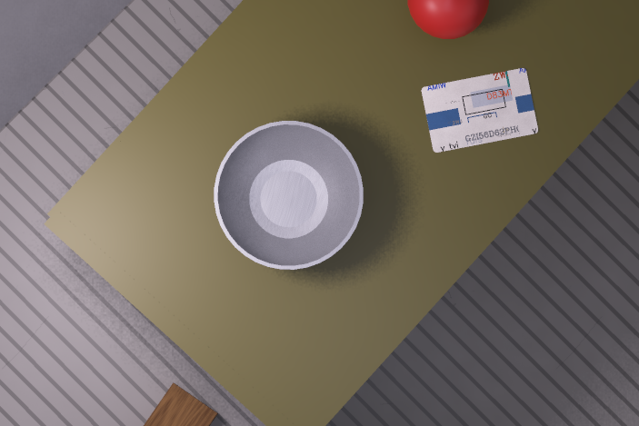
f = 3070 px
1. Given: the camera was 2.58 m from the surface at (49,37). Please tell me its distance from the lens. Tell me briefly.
Depth: 2.58 m.
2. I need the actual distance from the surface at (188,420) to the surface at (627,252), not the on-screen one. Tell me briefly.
Straight line: 0.3 m.
